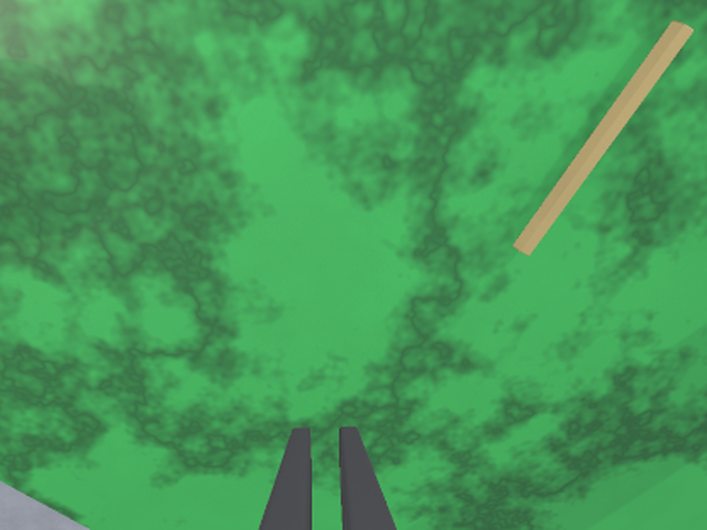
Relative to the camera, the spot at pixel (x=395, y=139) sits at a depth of 19.2 cm.
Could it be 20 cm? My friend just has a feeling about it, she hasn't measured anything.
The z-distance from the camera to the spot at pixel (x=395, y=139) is 19.2 cm.
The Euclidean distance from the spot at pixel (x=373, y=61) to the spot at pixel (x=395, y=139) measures 2.6 cm.
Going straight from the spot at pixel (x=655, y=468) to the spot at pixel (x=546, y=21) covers 21.3 cm.
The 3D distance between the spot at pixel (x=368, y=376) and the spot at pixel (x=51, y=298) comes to 12.9 cm.
